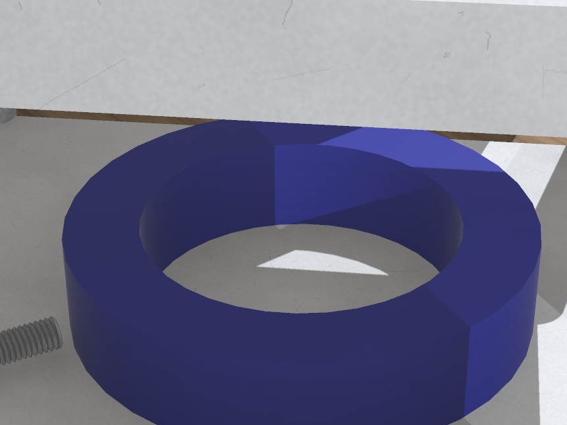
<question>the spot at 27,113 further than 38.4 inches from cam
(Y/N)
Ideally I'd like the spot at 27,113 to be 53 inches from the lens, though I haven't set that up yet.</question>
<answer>N</answer>
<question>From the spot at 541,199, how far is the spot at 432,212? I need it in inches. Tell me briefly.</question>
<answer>Close to 1.9 inches.</answer>
